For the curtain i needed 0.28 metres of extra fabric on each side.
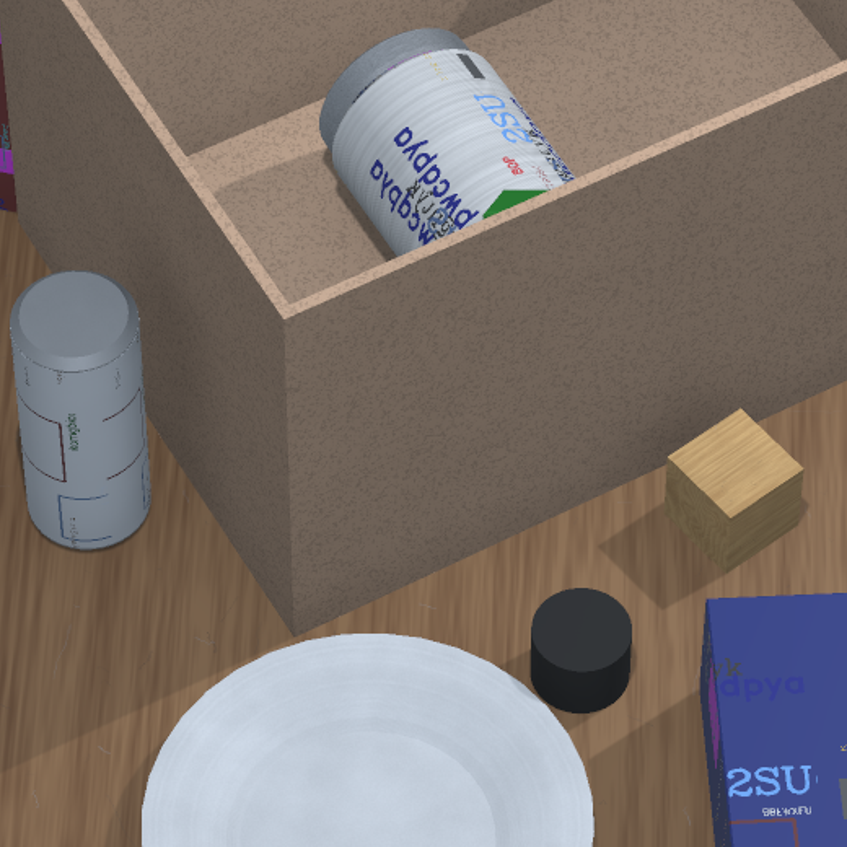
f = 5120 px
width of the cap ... 0.04 metres.
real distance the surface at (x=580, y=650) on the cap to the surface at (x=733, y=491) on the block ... 0.1 metres.
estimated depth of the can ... 2.11 metres.
